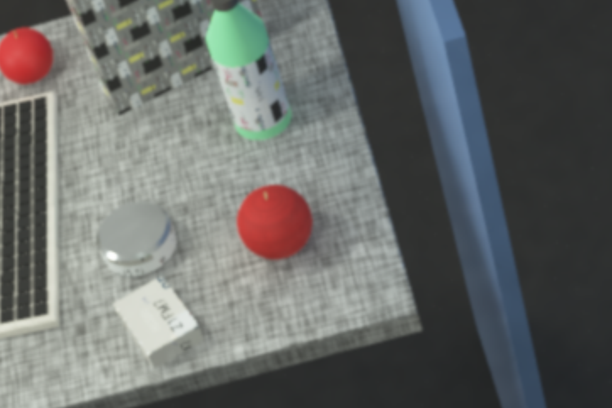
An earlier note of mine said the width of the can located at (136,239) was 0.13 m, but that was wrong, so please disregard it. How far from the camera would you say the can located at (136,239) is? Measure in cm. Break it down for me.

Real size ~ 8.3 cm
Endpoints: (102, 256), (170, 222)
Size in pixels = sqrt((170 - 102)**2 + (256 - 222)**2) = 76 px
Focal length ~ 2010 px
Depth = focal length * real size / size in pixels = 2010 * 8.3 / 76 = 219.5 cm
